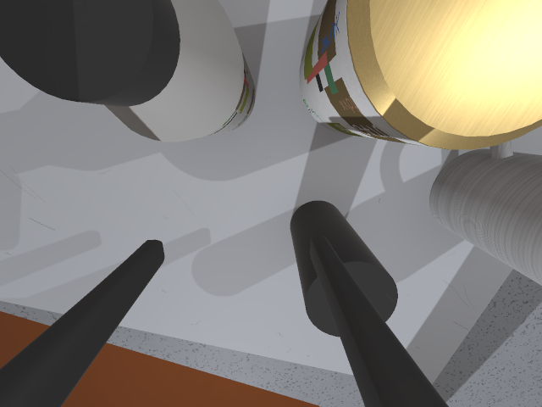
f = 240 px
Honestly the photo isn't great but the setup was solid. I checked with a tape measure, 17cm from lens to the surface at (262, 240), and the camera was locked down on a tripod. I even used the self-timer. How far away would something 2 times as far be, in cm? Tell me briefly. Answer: That would be 34cm.
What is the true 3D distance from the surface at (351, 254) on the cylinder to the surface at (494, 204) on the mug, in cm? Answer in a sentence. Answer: From the surface at (351, 254) on the cylinder to the surface at (494, 204) on the mug it is 8cm.
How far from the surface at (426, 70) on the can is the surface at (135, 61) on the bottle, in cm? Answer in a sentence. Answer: The segment joining the surface at (135, 61) on the bottle and the surface at (426, 70) on the can has a length of 6cm.
